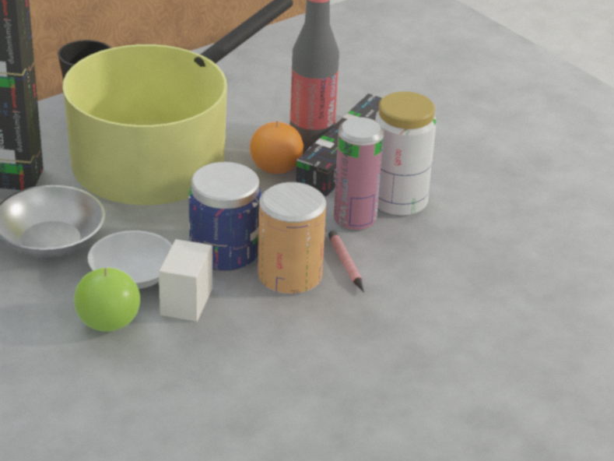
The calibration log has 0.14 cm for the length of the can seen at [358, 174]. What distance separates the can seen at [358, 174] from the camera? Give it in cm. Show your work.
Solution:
0.14 cm can't be right, so I'll go by the picture.
True size ~ 13.9 cm
Endpoints: (353, 229), (362, 118)
Size in the image = sqrt((362 - 353)**2 + (229 - 118)**2) = 111 px
Focal length ~ 1430 px
Distance = focal length * true size / size in the image = 1430 * 13.9 / 111 = 179.1 cm
